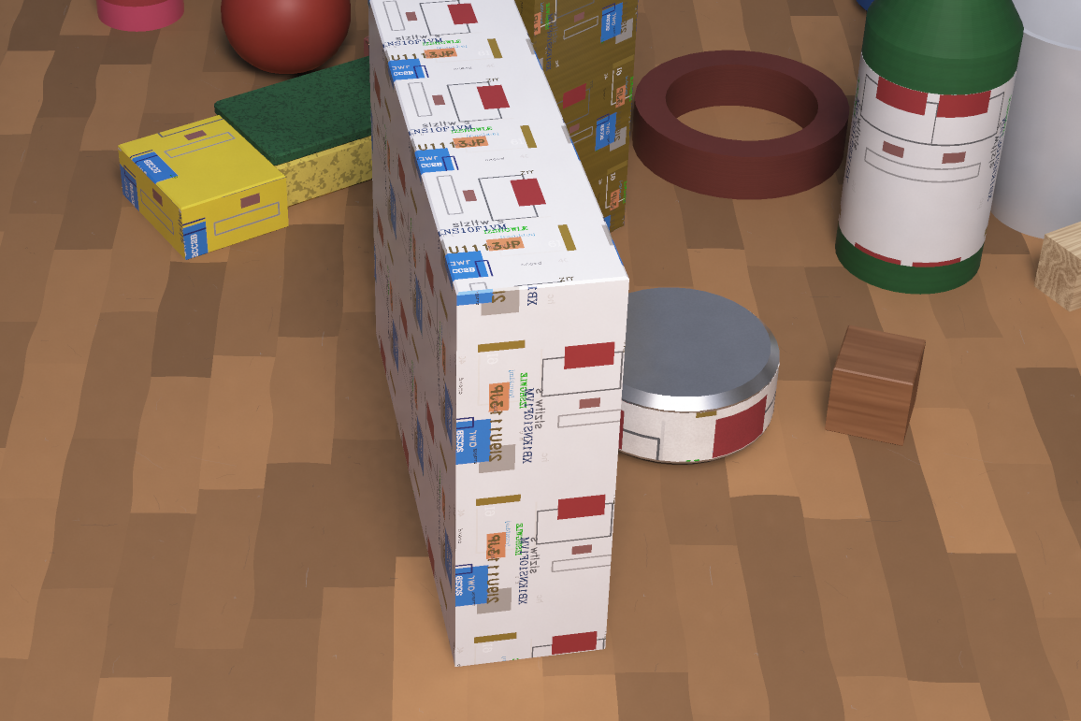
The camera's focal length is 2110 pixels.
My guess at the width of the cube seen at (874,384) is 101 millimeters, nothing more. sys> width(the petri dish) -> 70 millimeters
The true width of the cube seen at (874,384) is 34 millimeters.
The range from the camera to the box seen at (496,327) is 678 millimeters.
